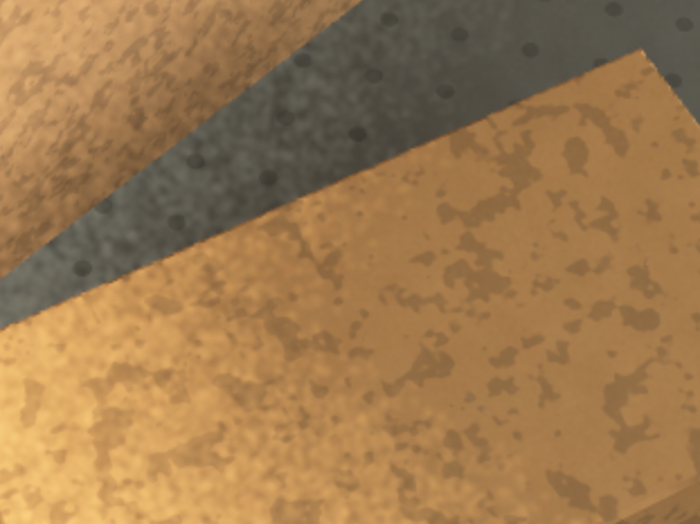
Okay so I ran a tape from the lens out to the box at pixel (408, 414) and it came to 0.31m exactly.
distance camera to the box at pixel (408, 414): 0.31m.
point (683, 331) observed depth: 0.32m.
